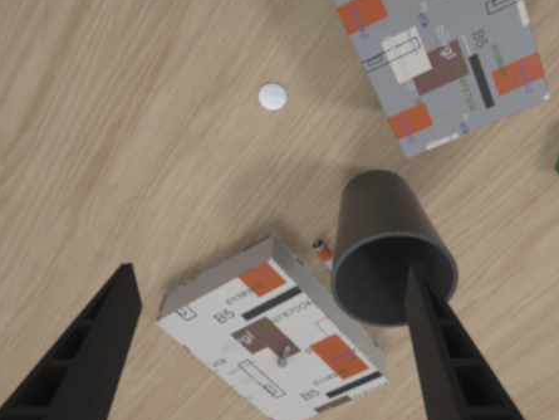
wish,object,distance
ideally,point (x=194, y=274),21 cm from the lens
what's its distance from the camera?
Roughly 45 cm.
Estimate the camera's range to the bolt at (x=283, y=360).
Roughly 45 cm.
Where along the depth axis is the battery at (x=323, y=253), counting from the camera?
Roughly 41 cm.
